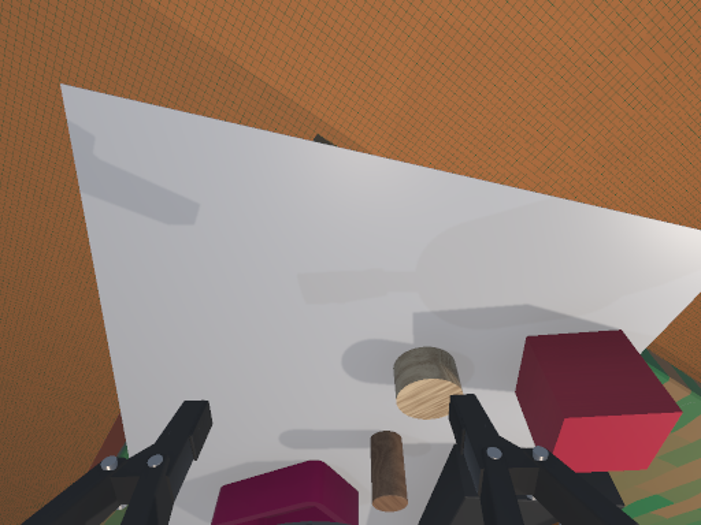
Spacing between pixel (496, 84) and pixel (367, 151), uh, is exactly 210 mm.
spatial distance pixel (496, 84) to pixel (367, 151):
210 mm
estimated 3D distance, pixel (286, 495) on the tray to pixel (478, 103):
567 mm
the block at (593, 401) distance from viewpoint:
154 mm
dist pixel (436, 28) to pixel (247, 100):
286 mm
